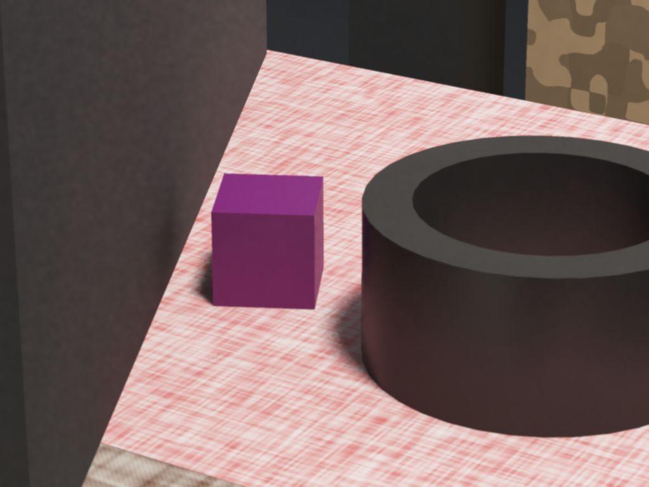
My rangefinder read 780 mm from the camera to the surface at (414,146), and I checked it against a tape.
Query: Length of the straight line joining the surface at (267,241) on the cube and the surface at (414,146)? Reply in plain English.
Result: I get 135 mm.
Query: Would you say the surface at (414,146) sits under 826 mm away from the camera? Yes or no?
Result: yes
